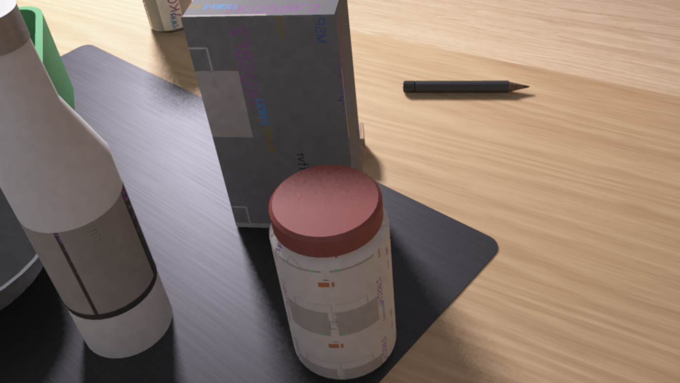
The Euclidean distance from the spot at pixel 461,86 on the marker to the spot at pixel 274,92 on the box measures 246 millimetres.
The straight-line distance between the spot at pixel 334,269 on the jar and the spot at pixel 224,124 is 161 millimetres.
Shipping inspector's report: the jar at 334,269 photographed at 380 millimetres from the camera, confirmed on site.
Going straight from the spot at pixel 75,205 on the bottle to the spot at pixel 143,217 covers 199 millimetres.
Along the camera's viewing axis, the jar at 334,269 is 380 millimetres out.
